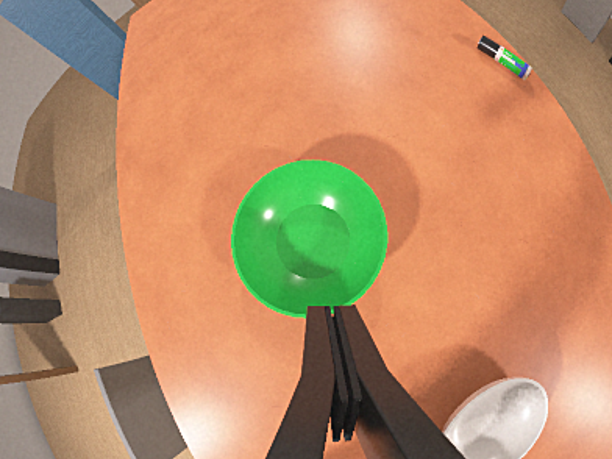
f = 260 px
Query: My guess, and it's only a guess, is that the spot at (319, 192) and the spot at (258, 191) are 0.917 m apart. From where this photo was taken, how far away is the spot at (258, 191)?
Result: roughly 0.214 m
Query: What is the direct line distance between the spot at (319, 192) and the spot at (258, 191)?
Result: roughly 0.052 m
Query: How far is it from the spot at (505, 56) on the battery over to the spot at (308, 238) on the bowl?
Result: roughly 0.308 m
